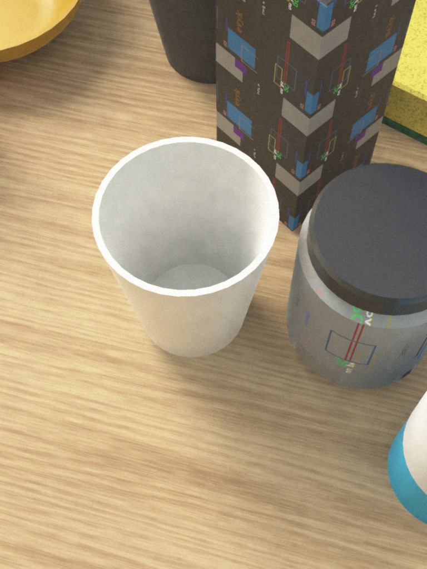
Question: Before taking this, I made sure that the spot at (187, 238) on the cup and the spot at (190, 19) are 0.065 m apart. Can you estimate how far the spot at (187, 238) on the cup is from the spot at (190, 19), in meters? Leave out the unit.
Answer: 0.065

